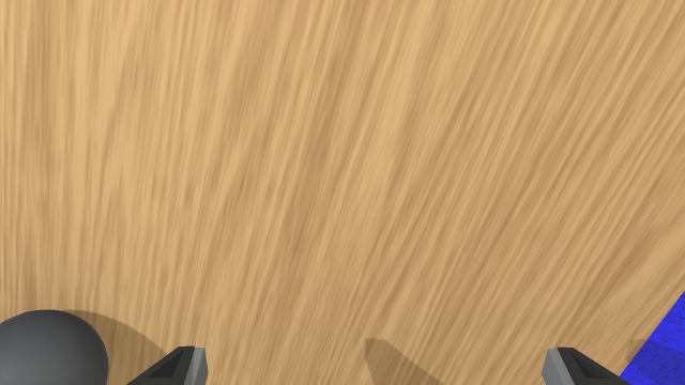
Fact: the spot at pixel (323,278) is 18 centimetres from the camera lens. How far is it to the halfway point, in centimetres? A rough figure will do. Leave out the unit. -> 9
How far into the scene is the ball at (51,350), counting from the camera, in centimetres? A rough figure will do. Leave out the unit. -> 16
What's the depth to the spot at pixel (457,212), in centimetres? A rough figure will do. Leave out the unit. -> 17
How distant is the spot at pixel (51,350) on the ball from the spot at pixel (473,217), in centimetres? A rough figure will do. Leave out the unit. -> 13
